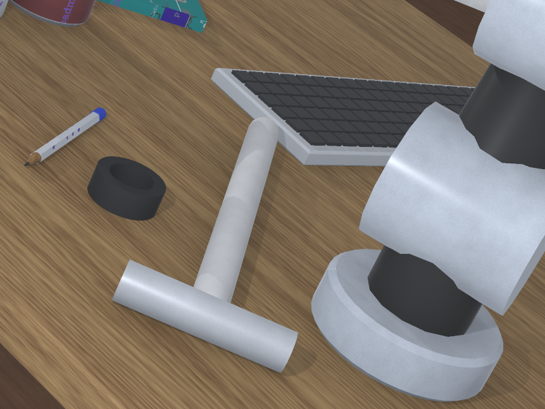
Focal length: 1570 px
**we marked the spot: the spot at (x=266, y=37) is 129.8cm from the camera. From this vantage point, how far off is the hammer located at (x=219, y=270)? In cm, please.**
86.2

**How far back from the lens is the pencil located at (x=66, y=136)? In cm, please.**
96.3

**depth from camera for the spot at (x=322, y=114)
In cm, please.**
115.3

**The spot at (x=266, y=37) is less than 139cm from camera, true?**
Yes

